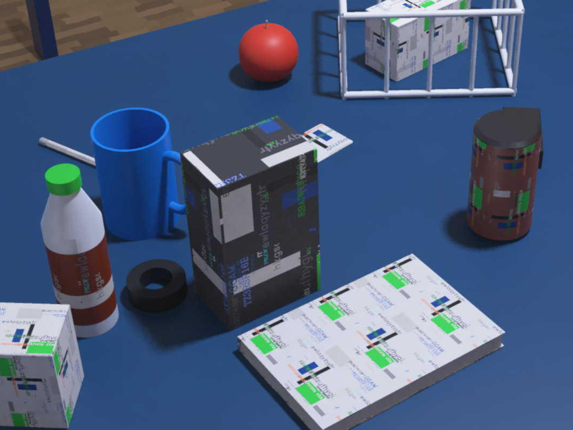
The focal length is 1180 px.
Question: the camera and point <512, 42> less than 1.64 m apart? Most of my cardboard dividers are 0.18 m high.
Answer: yes

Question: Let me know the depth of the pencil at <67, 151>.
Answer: approximately 1.34 m

